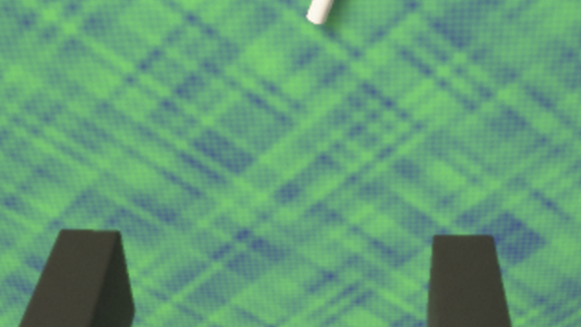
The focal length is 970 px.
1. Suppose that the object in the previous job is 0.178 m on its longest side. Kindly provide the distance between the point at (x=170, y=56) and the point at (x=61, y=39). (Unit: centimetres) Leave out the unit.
2.7
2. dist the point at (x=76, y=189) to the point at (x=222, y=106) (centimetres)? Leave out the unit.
5.3
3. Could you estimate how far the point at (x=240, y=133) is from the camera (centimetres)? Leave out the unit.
26.3
